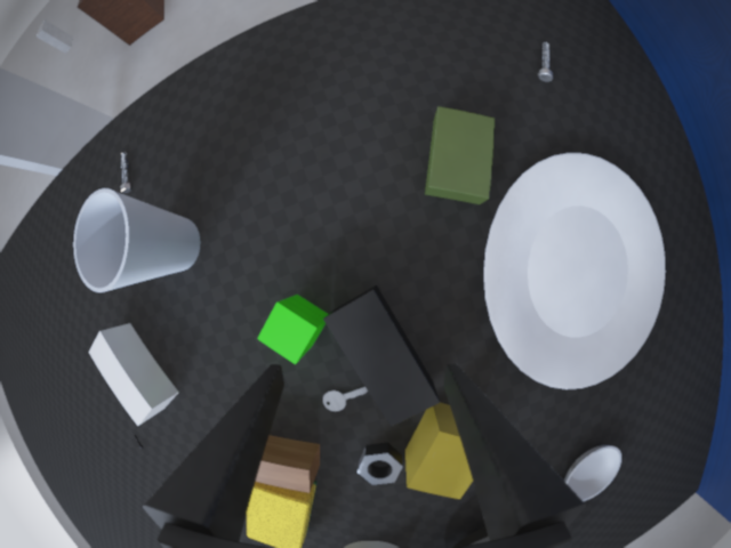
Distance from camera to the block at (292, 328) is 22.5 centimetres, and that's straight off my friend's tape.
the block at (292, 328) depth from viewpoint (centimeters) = 22.5
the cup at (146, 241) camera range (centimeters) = 19.4
